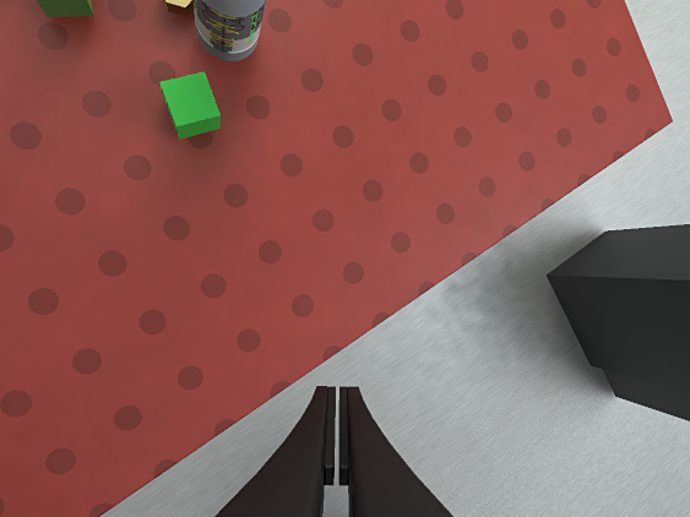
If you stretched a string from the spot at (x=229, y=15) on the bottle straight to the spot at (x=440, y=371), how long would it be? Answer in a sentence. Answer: They're about 1149 millimeters apart.
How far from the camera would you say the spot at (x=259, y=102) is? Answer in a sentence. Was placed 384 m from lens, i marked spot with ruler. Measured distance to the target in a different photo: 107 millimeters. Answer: 384 m can't be right. It looks like about 384 millimeters.
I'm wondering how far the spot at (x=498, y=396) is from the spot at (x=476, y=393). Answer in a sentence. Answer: My estimate is 81 millimeters.
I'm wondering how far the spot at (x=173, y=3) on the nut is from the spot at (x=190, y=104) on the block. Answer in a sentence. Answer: It's about 92 millimeters.
